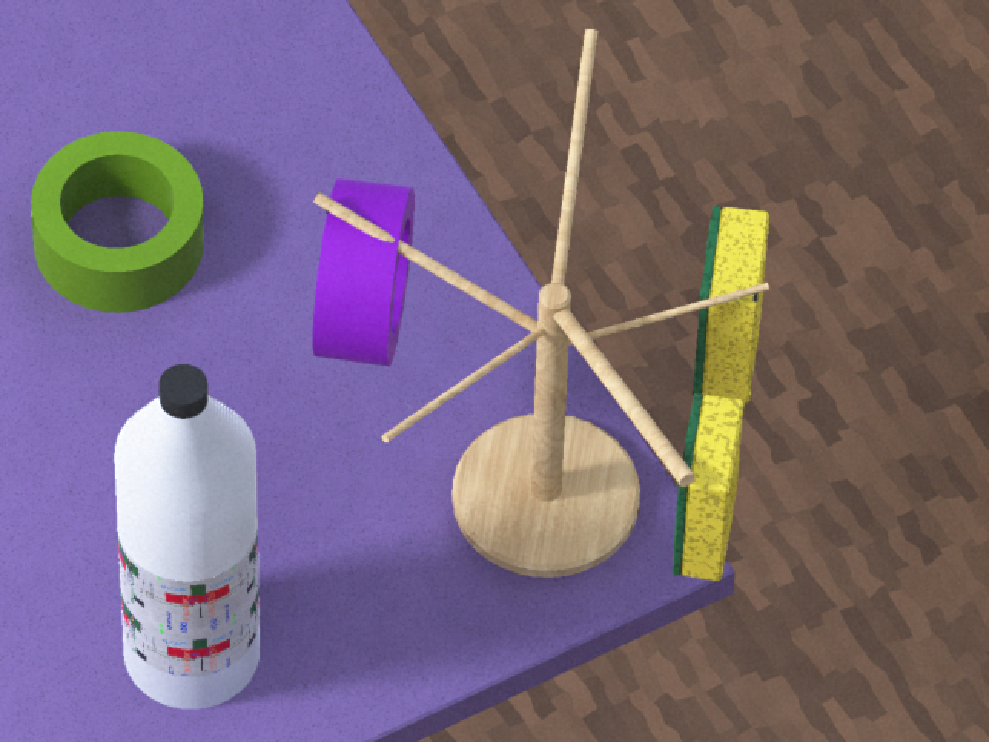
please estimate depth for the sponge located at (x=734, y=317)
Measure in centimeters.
approximately 465 cm
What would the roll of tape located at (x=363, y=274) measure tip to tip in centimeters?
approximately 11 cm
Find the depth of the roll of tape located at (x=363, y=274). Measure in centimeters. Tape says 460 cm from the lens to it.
460 cm
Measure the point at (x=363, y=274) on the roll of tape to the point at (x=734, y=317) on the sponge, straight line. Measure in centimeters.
approximately 24 cm
